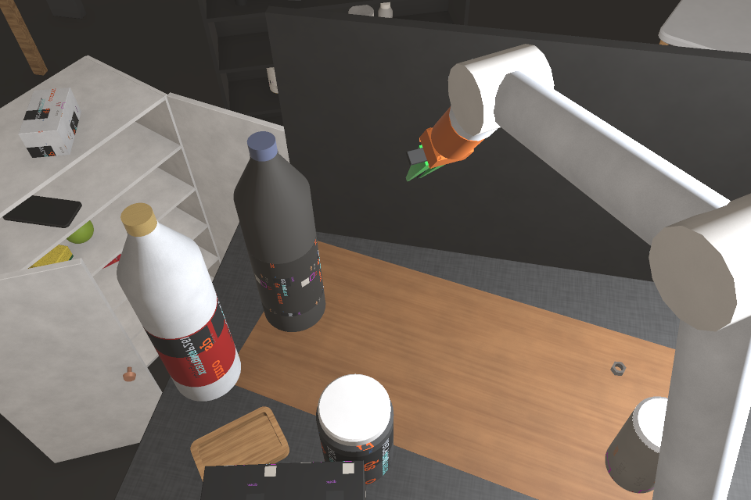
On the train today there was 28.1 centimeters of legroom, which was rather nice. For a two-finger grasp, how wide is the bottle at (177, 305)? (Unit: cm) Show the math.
Depth ≈ 69.5 cm
Endpoints: (139, 320), (210, 281)
Span in the image = √((210 - 139)² + (320 - 281)²) = 81 px
Focal length ≈ 650 px
Actual span = depth × span in the image / focal length = 69.5 × 81 / 650 = 8.7 cm
